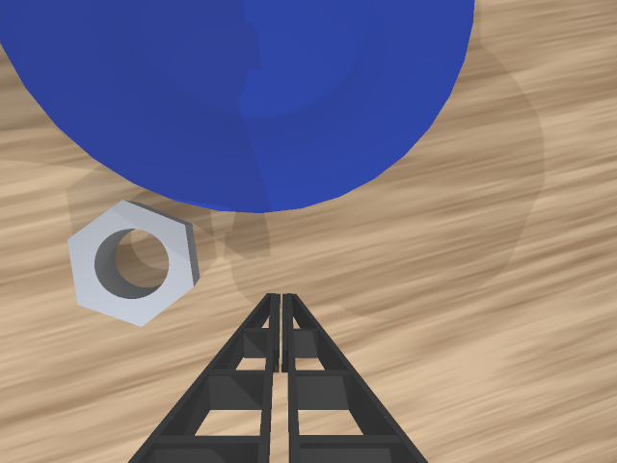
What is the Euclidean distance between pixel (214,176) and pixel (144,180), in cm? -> 2.4 centimeters
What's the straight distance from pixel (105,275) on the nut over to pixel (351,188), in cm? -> 9.6 centimeters
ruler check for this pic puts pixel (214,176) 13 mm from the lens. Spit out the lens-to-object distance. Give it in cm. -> 13 mm can't be right. It looks like about 12.9 centimeters.
